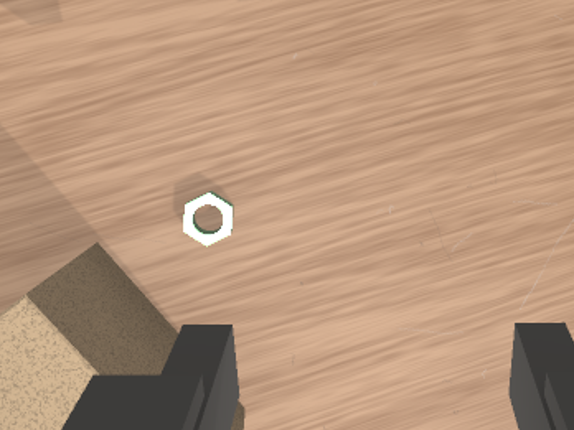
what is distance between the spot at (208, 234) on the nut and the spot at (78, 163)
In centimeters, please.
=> 6.1
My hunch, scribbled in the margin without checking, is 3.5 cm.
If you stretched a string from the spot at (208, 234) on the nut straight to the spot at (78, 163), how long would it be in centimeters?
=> 6.1
